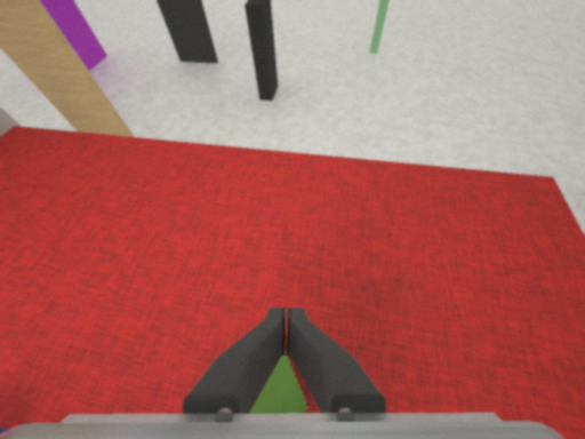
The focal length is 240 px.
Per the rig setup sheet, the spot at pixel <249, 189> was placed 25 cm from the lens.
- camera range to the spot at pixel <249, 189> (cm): 25
